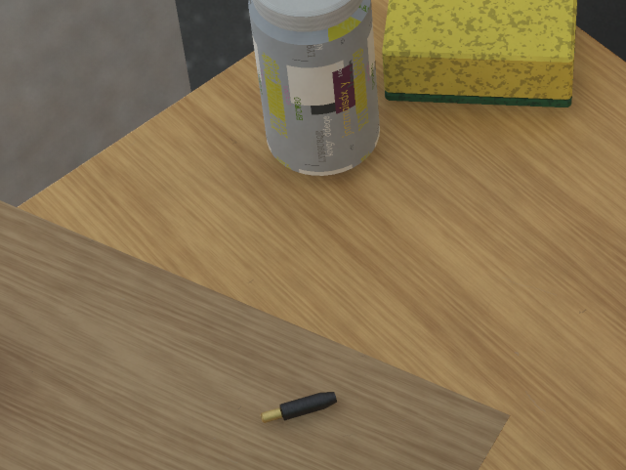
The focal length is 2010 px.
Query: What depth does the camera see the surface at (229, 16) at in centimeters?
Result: 206.7 cm.
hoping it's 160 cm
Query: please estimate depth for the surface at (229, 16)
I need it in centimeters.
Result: 206.7 cm.
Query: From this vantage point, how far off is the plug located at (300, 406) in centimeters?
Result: 101.9 cm.
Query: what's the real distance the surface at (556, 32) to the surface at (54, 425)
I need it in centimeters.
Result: 35.4 cm.
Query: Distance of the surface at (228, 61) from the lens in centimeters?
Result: 202.8 cm.
